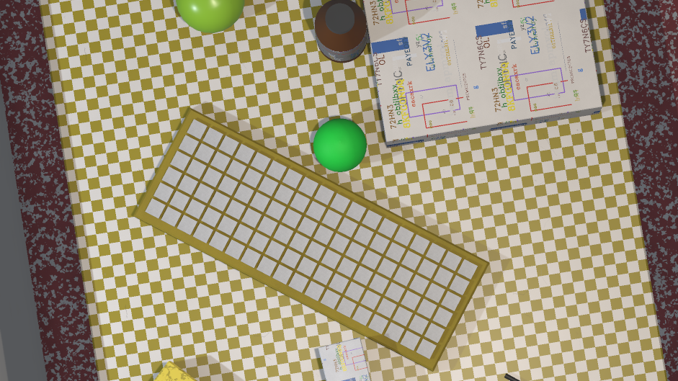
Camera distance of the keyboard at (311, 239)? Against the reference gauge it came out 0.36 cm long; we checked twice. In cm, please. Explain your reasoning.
0.36 cm can't be right, so I'll go by the picture.
Physical span ~ 35.7 cm
Endpoints: (162, 162), (461, 317)
Span in the image = sqrt((461 - 162)**2 + (317 - 162)**2) = 337 px
Focal length ~ 3300 px
Distance = focal length * physical span / span in the image = 3300 * 35.7 / 337 = 349.6 cm
